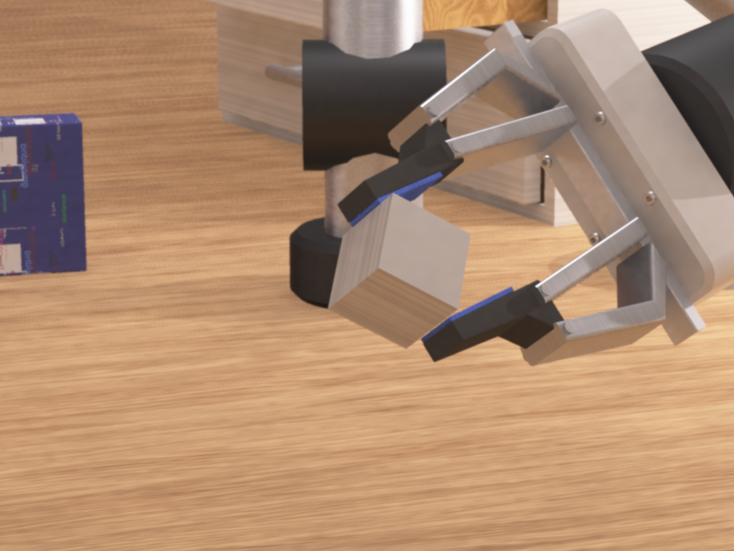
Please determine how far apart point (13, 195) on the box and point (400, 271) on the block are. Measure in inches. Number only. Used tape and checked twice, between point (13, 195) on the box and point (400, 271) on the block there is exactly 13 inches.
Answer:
13
